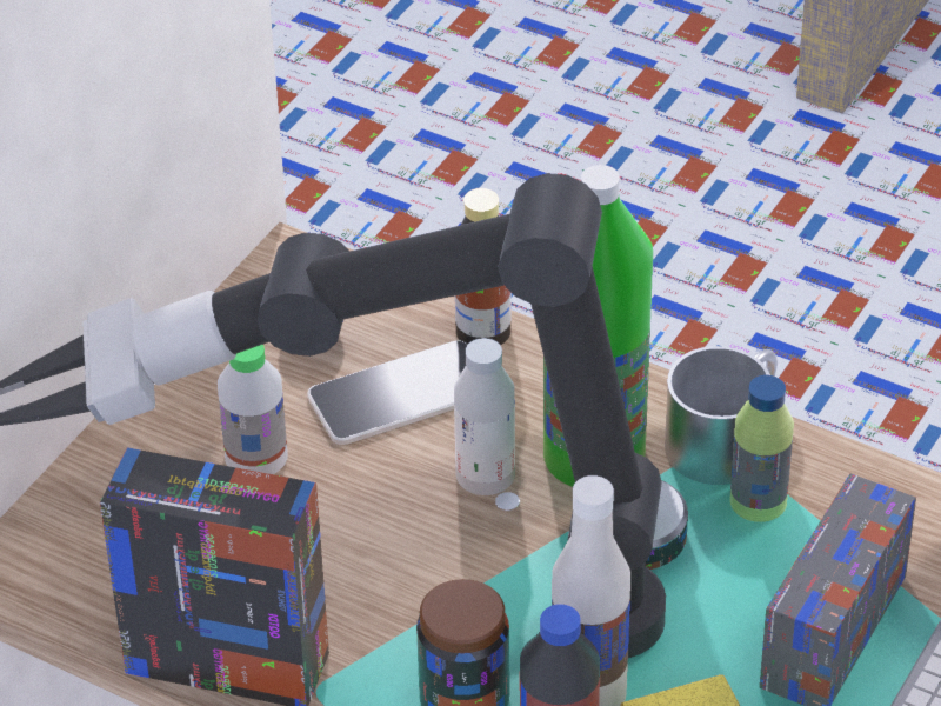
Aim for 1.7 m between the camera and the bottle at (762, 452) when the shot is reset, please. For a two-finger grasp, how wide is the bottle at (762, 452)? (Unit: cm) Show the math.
Distance from the camera ≈ 236.4 cm
Edge pixels: (734, 446), (790, 451)
Span in pixels = √((790 - 734)² + (451 - 446)²) = 56 px
Focal length ≈ 2870 px
Actual span = distance from the camera × span in pixels / focal length = 236.4 × 56 / 2870 = 4.6 cm
